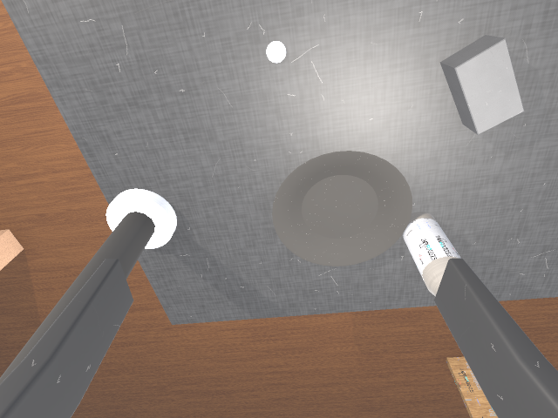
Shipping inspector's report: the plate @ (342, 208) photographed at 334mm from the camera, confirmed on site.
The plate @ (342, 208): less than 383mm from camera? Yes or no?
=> yes
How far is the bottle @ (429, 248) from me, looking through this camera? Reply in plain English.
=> It's 292mm away.
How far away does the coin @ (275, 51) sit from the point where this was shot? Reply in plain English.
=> The depth is 256mm.
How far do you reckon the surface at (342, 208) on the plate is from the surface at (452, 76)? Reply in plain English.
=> It comes to 152mm.
